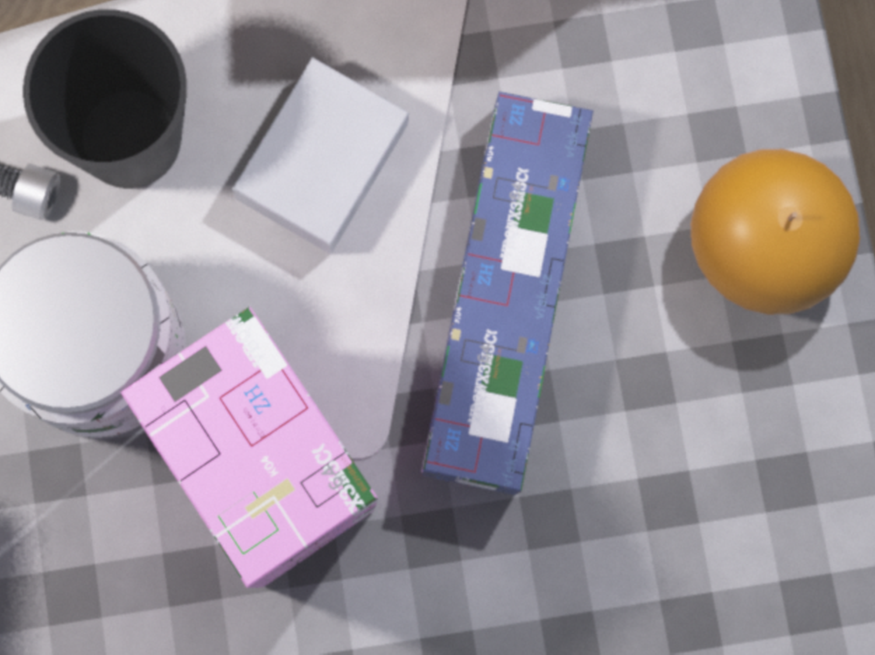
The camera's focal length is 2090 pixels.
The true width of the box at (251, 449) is 2.5 inches.
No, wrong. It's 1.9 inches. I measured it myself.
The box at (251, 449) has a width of 1.9 inches.
